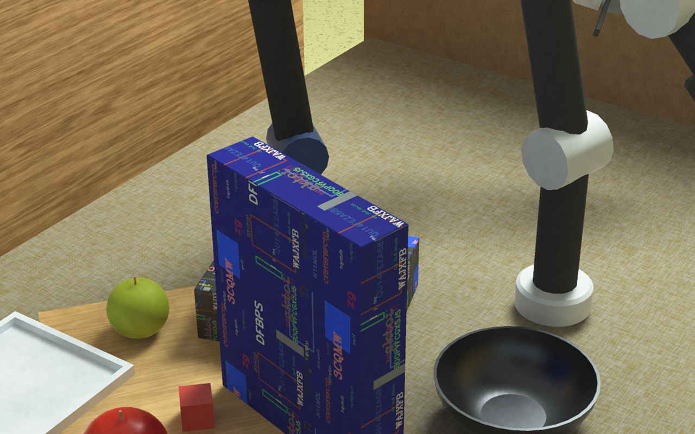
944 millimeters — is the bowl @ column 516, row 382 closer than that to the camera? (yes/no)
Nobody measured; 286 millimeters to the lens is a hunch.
no
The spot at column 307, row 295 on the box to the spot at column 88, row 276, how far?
445 millimeters
